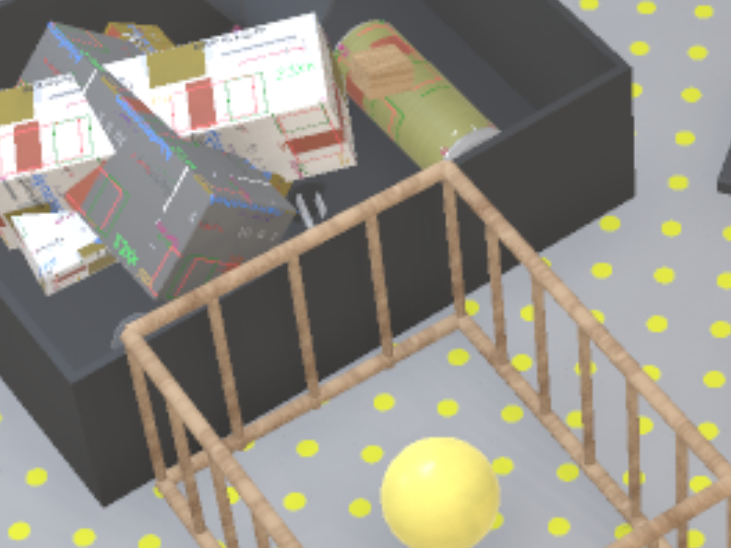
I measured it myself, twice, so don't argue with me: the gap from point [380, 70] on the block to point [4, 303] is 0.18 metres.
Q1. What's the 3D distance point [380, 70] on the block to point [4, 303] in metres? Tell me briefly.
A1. Straight line: 0.18 metres.

